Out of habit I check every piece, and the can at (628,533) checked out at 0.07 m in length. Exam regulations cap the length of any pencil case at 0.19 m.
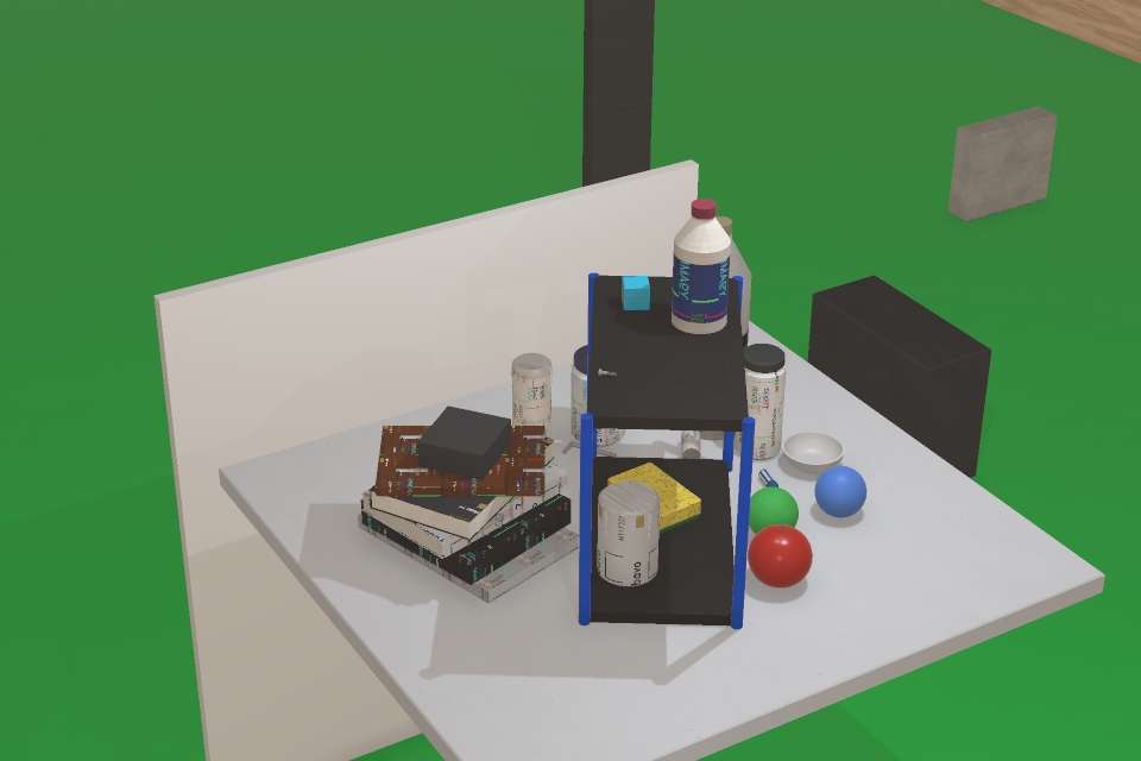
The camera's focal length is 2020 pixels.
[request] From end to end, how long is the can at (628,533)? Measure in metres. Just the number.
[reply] 0.07
